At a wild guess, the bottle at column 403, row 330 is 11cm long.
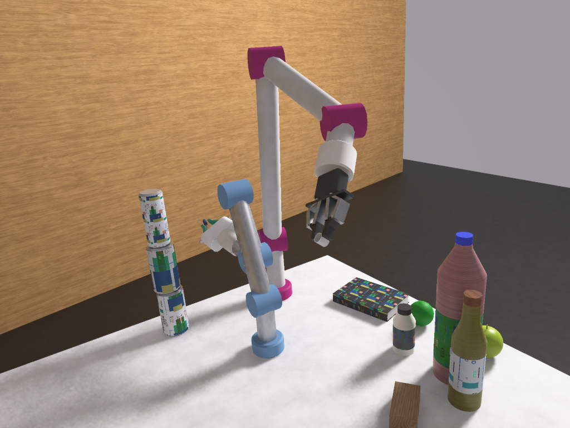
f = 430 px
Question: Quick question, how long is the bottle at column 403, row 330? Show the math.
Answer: Distance: about 95.5 cm
Opposite edges: (403, 355), (405, 303)
Apparent size = sqrt((405 - 403)^2 + (355 - 303)^2) = 52 px
Actual size = distance * apparent size / focal length = 95.5 * 52 / 430 = 11.5 cm
